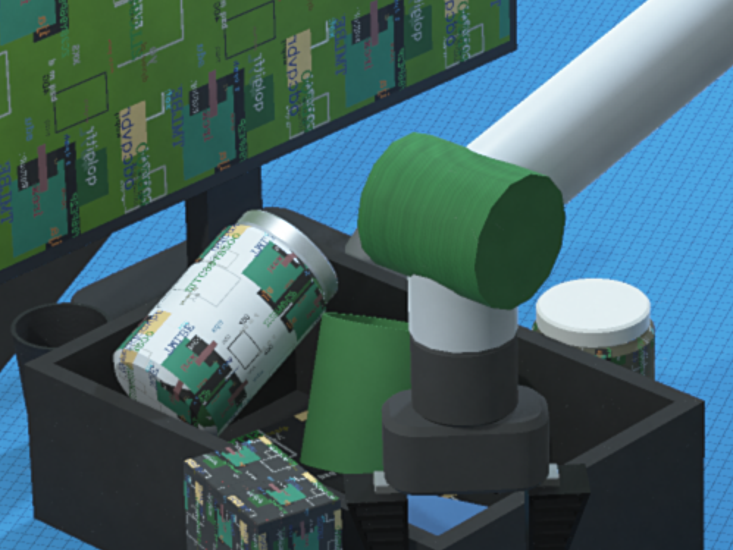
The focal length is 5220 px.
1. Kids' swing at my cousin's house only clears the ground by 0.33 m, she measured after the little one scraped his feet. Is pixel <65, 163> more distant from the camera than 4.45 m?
No
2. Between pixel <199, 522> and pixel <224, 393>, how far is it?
0.19 m
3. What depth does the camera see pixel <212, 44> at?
3.75 m
